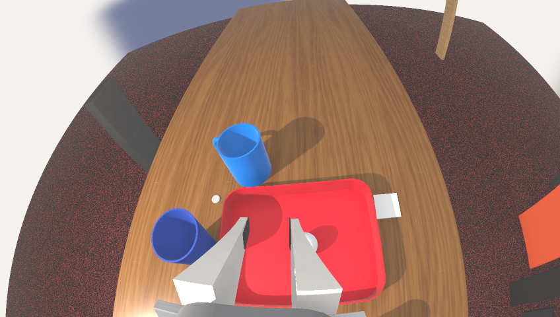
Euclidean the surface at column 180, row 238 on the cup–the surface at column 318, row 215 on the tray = 25.8 cm
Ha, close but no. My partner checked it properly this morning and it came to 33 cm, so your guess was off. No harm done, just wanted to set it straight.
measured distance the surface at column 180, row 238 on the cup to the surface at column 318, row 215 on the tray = 33 cm
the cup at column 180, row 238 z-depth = 46.3 cm
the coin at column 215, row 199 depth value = 56.5 cm
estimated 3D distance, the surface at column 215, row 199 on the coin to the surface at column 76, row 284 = 275.3 cm
